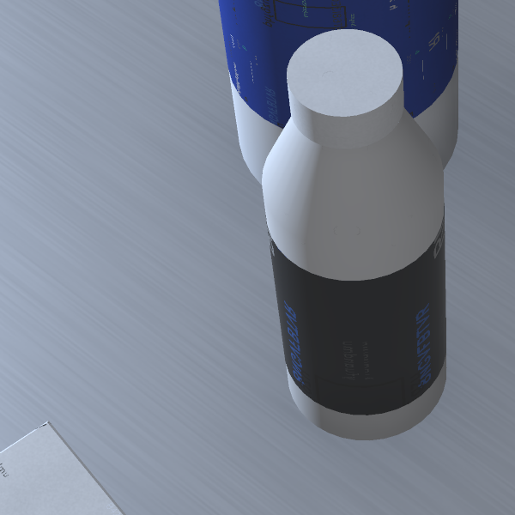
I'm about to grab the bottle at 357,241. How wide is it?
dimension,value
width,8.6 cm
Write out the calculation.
Real size ~ 8.6 cm (as stated)
No estimate is needed, so the answer is 8.6 cm.
